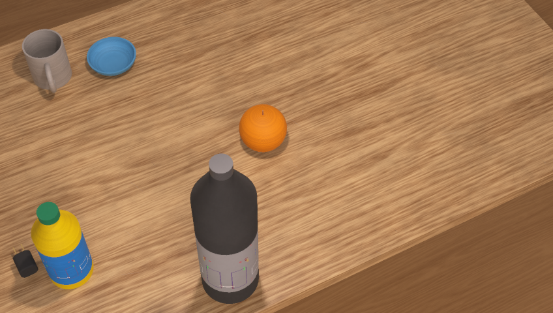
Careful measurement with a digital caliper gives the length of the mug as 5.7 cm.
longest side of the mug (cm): 5.7
